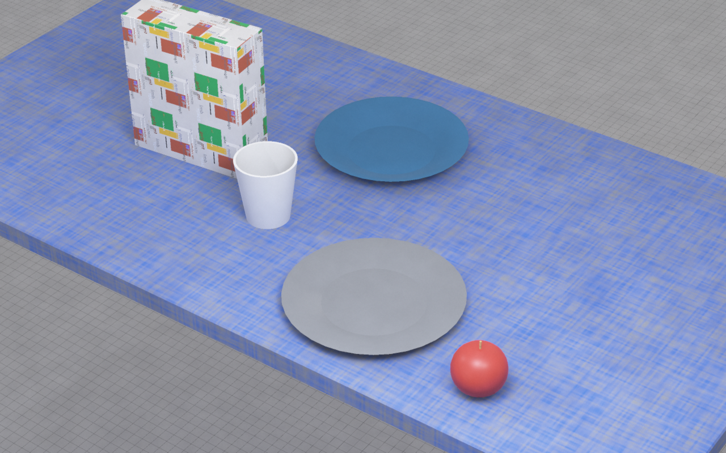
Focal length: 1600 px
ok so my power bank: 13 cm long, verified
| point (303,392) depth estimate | 299 cm |
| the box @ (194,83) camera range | 205 cm |
